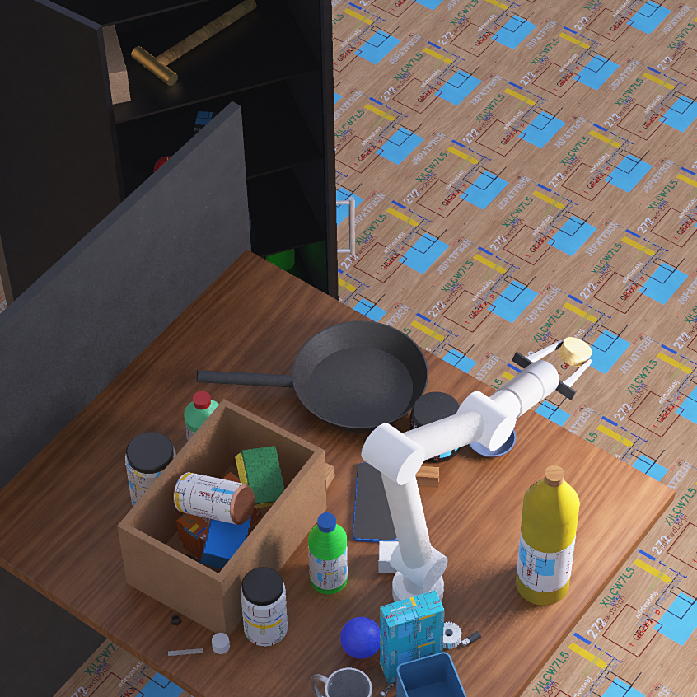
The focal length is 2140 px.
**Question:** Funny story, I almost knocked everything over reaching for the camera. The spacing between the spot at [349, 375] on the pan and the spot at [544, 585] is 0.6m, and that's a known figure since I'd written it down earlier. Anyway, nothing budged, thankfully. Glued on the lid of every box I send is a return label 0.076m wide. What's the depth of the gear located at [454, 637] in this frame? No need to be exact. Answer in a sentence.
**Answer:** The camera sees the gear located at [454, 637] at a depth of 3.6m.

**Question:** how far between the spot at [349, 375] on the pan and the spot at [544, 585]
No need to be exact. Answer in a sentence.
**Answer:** The distance from the spot at [349, 375] on the pan to the spot at [544, 585] is 0.6m.

